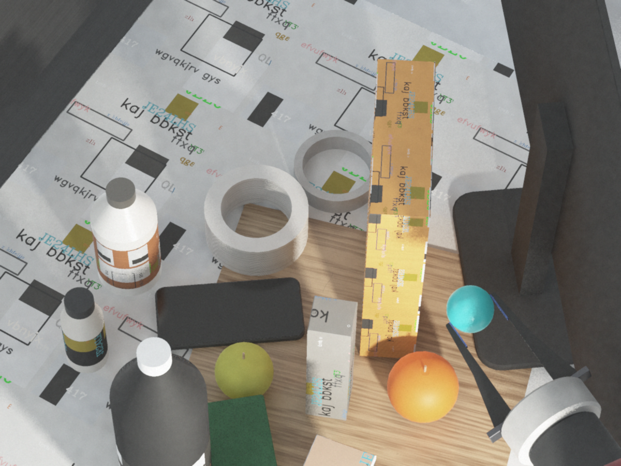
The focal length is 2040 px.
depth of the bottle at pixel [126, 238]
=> roughly 2.08 m
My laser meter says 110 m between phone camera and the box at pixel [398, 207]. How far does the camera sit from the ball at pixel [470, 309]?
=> roughly 1.81 m
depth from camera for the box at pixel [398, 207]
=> About 1.91 m, going by the photo. Is 110 m a typo?
